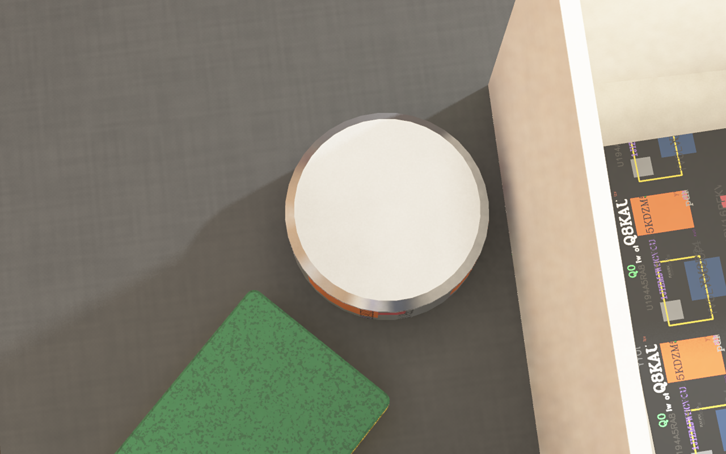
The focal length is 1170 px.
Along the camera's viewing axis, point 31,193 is 52 cm out.
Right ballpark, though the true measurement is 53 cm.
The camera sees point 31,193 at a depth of 53 cm.
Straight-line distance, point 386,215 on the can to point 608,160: 10 cm.
